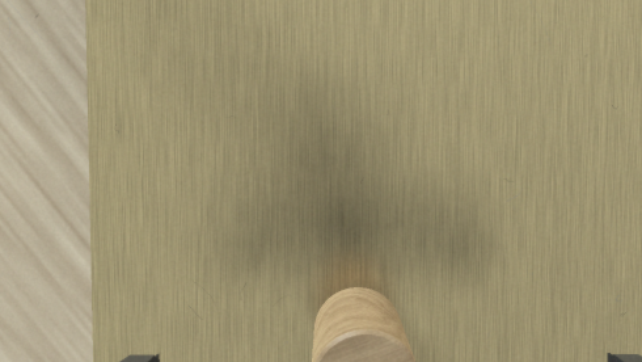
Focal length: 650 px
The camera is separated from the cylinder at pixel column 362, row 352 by 0.184 m.
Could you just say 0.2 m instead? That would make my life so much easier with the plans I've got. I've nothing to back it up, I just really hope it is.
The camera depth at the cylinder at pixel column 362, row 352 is 0.184 m.
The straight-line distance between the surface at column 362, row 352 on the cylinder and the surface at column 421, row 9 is 0.118 m.
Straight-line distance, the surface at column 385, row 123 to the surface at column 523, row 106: 0.049 m.
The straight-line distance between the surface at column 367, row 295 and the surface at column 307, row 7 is 0.101 m.
